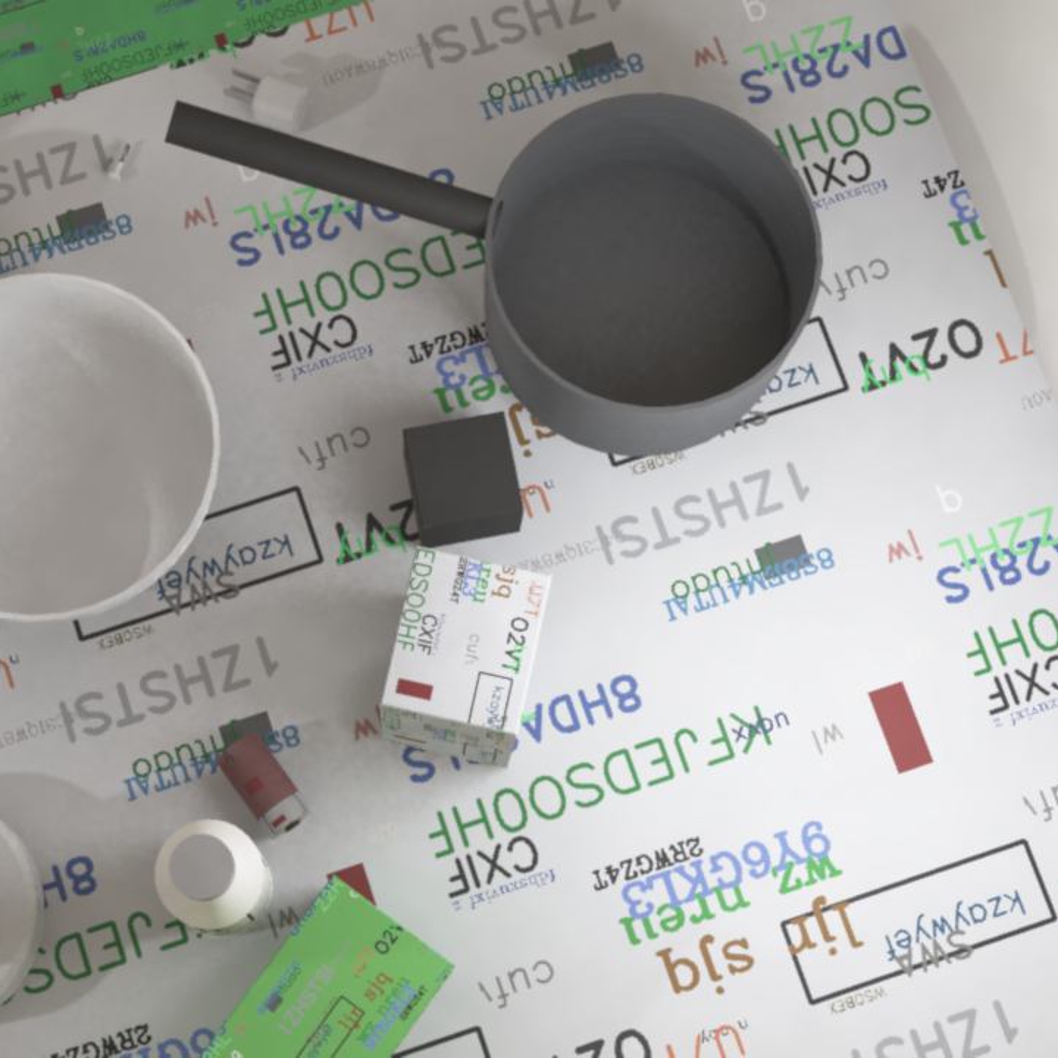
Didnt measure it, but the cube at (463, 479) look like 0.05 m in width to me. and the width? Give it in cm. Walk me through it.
Distance from the camera ≈ 120.9 cm
Endpoints: (410, 490), (515, 470)
Size in the image = sqrt((515 - 410)^2 + (490 - 470)^2) = 107 px
Focal length ≈ 2370 px
Physical size = distance from the camera * size in the image / focal length = 120.9 * 107 / 2370 = 5.5 cm
